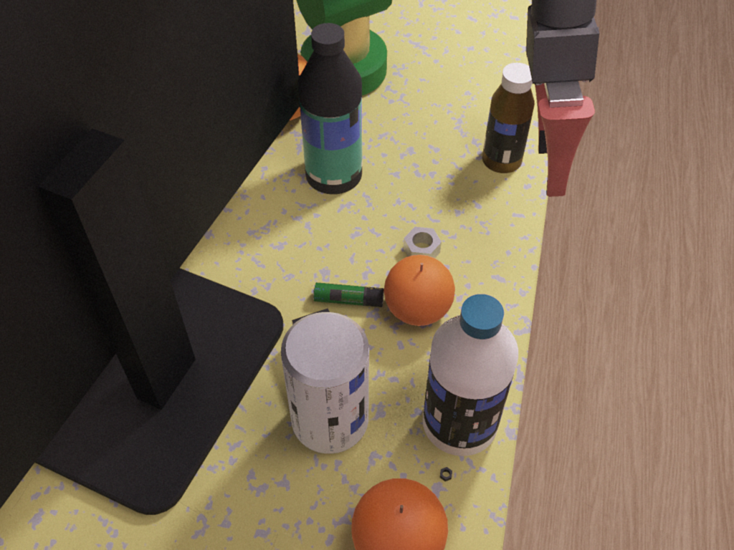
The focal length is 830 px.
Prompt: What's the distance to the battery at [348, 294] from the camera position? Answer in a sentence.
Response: The battery at [348, 294] sits about 77.2 centimetres away.

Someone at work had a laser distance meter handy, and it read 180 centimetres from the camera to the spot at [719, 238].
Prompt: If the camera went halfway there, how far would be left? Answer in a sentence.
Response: That comes to 90 centimetres.

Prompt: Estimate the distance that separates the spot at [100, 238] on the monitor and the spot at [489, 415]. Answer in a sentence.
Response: It comes to 31.2 centimetres.

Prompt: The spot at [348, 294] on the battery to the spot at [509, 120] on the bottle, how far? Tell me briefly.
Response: 23.7 centimetres

